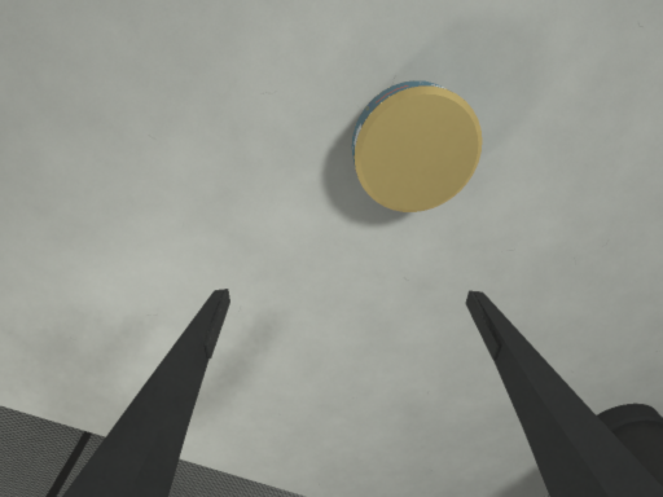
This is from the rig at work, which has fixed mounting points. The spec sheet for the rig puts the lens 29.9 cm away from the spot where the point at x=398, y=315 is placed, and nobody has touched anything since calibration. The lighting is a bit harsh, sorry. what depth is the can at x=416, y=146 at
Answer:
Depth: 19.8 cm.
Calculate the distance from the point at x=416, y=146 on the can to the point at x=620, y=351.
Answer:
I get 29 cm.
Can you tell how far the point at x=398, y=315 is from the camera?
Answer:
That's 29.9 cm.
